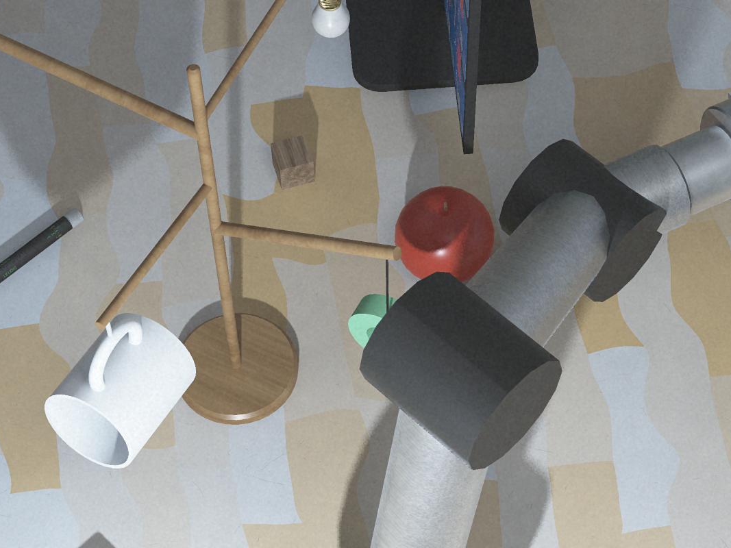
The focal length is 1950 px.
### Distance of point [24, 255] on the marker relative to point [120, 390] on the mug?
Around 35 cm.

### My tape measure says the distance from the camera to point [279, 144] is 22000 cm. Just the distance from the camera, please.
Roughly 170 cm. The 22000 cm figure must have the wrong number or unit.

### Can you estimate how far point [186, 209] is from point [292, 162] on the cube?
Around 34 cm.

